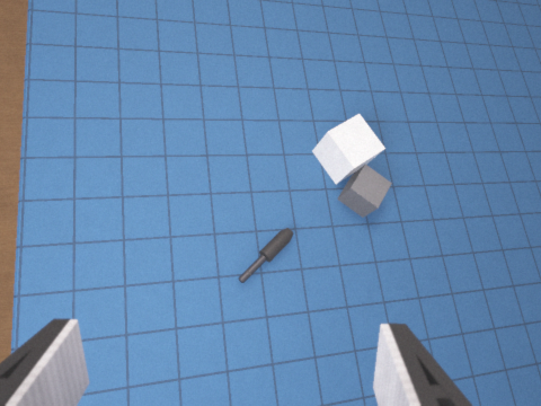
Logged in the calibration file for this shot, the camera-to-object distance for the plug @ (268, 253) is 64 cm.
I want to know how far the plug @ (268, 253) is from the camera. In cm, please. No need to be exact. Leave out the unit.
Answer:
64
